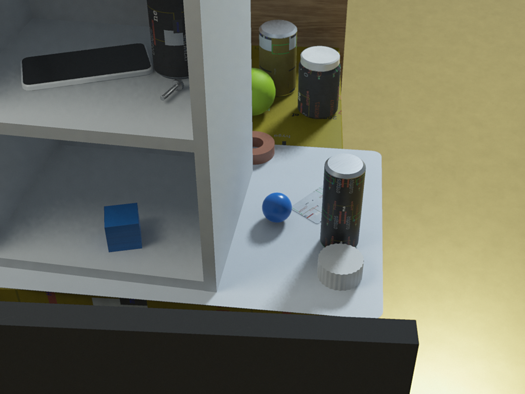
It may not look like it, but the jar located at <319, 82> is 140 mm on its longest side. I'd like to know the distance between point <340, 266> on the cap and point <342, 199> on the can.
99 mm
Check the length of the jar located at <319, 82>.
140 mm
